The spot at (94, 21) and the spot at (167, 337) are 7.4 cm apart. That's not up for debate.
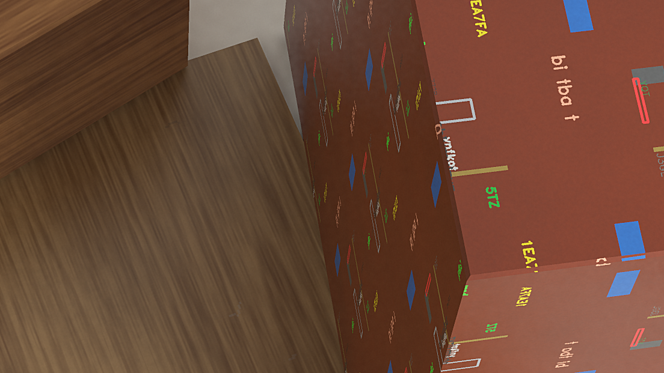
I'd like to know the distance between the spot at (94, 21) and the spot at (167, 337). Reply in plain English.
The segment joining the spot at (94, 21) and the spot at (167, 337) has a length of 7.4 cm.
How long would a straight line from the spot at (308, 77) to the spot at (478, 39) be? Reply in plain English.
A string stretched from the spot at (308, 77) to the spot at (478, 39) would measure 15.5 cm.
